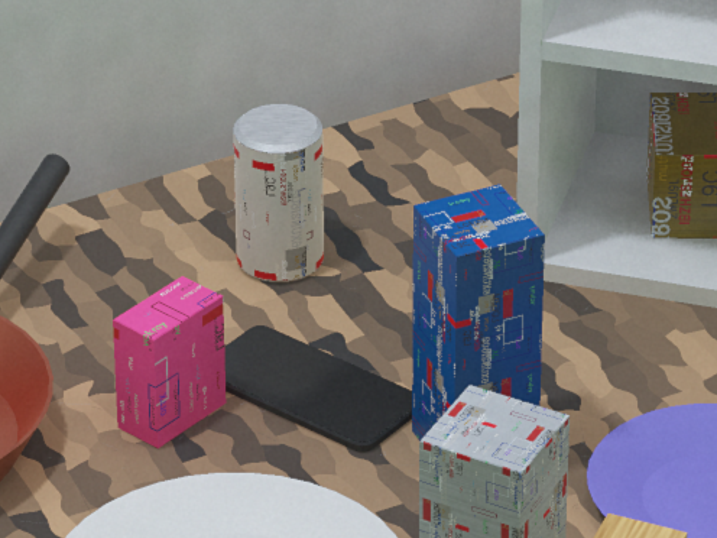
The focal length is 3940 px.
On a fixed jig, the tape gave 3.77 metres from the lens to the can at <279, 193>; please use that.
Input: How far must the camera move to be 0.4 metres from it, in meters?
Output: 3.37 metres
